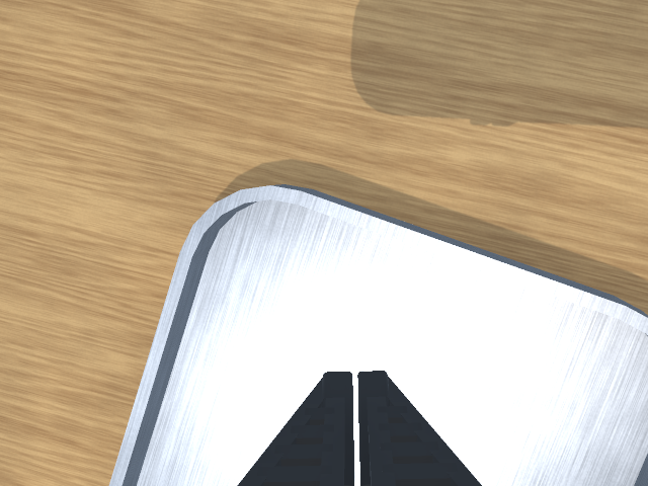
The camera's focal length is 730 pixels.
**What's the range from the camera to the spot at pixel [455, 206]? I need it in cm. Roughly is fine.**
roughly 26cm

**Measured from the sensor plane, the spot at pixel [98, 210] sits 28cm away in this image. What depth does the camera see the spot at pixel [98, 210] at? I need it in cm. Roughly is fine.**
28cm

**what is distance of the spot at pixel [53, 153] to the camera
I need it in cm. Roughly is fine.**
roughly 28cm

